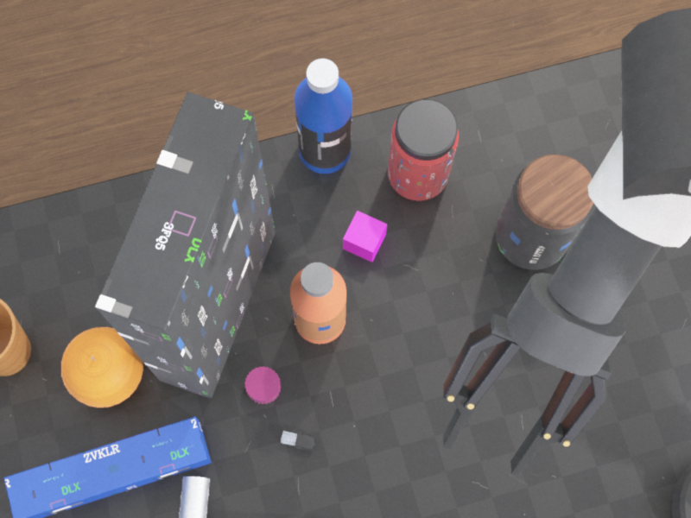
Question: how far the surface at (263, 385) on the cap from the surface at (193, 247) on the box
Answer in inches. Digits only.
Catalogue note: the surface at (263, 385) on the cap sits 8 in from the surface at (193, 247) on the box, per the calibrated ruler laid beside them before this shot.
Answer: 8

